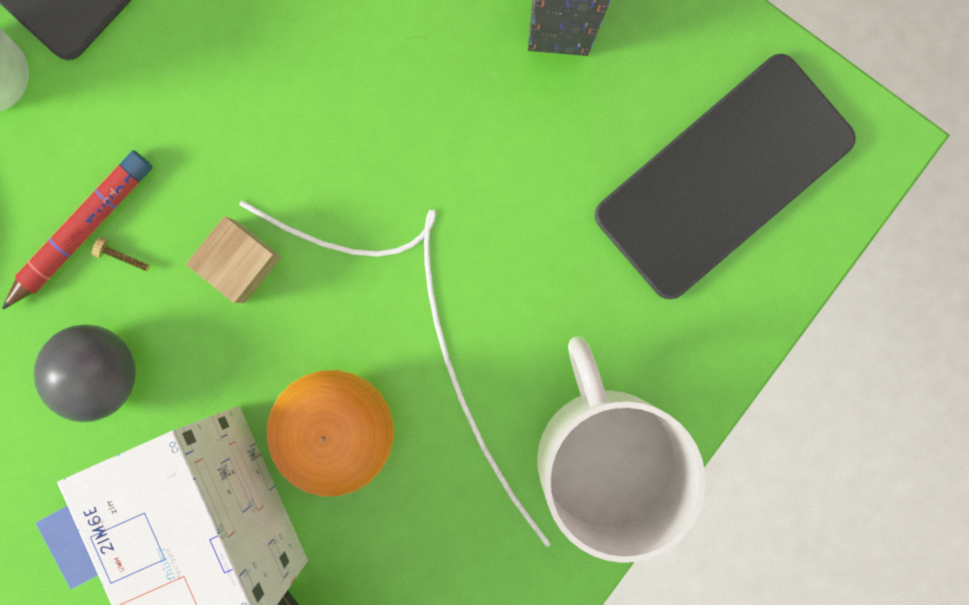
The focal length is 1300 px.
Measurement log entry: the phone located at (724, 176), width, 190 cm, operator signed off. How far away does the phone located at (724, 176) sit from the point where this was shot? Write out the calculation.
190 cm can't be right, so I'll go by the picture.
Actual size: about 7.3 cm
Endpoints: (685, 130), (765, 223)
Size in the image = sqrt((765 - 685)^2 + (223 - 130)^2) = 123 px
Depth = focal length * actual size / size in the image = 1300 * 7.3 / 123 = 77.2 cm
